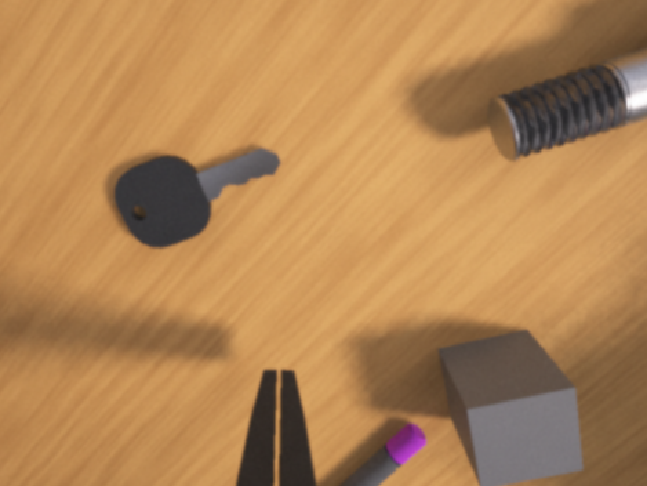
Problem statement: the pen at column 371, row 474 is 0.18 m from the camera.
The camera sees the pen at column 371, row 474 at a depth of 0.18 m.
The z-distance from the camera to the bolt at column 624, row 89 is 0.122 m.
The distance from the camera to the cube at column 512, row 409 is 0.145 m.
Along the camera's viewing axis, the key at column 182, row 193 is 0.143 m out.
